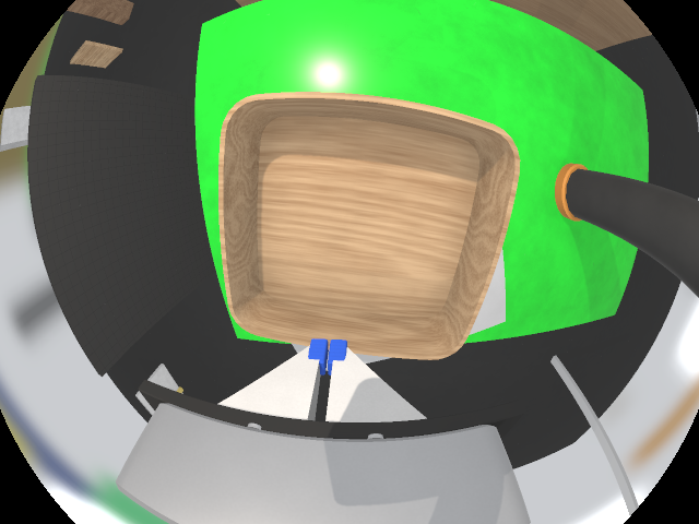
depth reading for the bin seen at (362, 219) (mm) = 292
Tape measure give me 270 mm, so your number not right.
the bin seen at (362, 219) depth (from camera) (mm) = 270
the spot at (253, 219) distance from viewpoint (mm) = 270
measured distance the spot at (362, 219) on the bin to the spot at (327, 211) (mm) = 42
